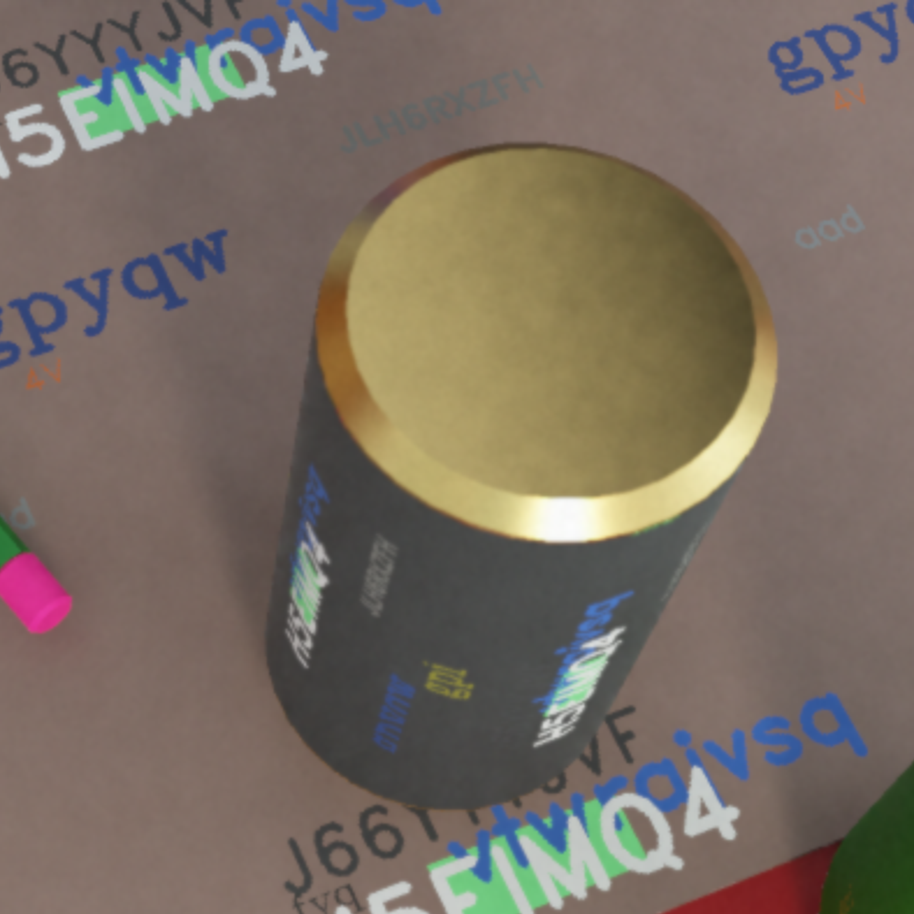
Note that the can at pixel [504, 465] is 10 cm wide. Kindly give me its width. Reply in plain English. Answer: 10 cm
